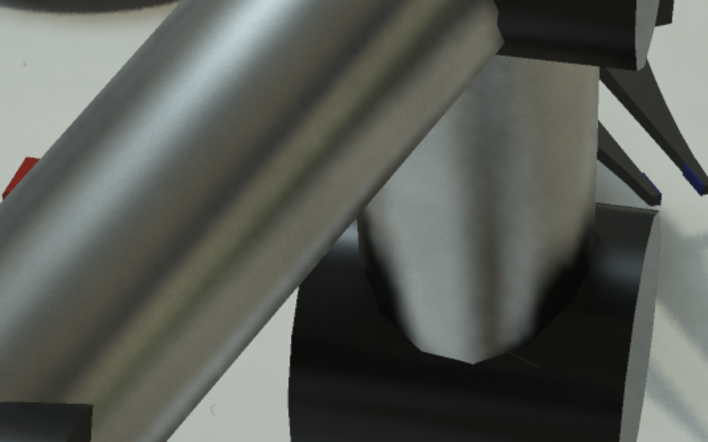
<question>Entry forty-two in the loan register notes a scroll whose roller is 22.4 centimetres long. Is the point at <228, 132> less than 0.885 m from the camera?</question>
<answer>Yes.</answer>
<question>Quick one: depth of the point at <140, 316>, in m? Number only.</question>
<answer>0.647</answer>
